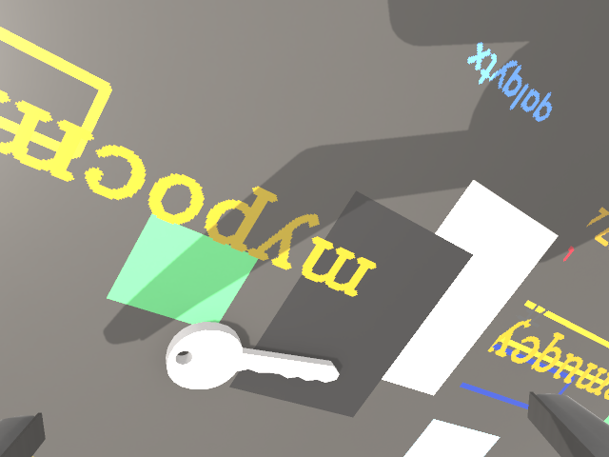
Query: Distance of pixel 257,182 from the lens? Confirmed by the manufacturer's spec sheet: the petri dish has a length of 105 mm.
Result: 106 mm
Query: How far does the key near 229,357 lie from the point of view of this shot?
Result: 120 mm
